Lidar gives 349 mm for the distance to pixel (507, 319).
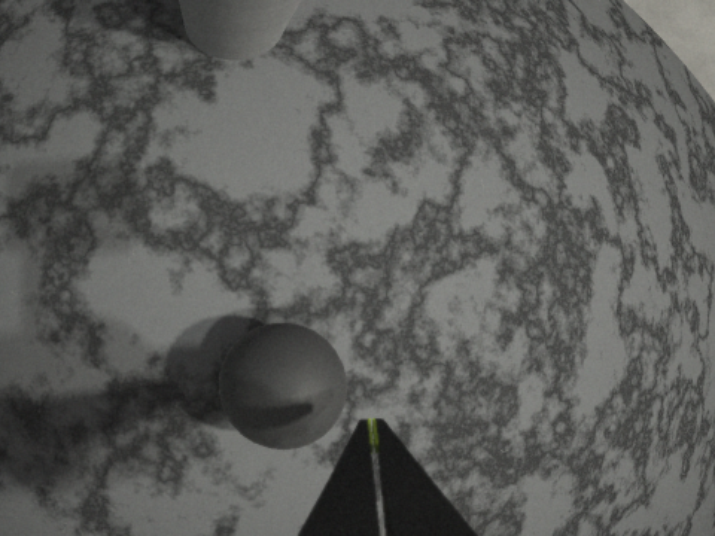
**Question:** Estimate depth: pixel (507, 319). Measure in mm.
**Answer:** 349 mm.

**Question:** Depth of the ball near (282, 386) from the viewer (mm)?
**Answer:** 205 mm.

